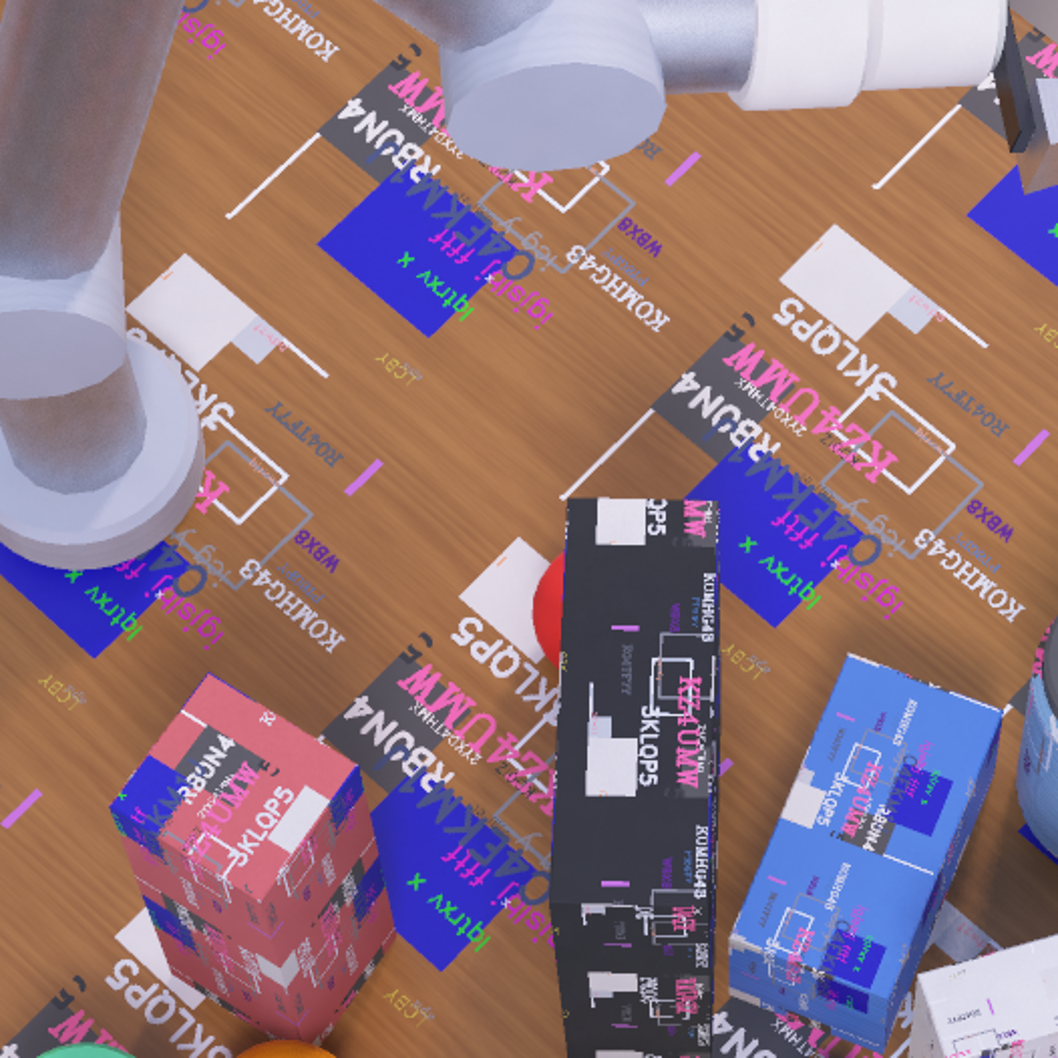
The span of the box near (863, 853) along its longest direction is 14 cm.
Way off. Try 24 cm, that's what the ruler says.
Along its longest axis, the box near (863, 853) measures 24 cm.
